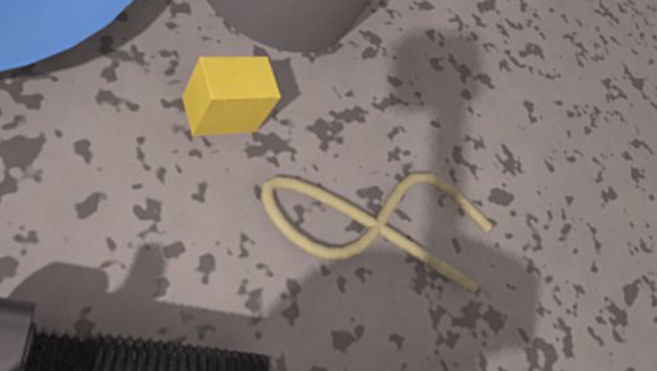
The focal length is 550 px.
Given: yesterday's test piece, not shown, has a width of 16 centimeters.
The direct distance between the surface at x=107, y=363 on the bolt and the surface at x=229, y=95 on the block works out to 11 centimeters.
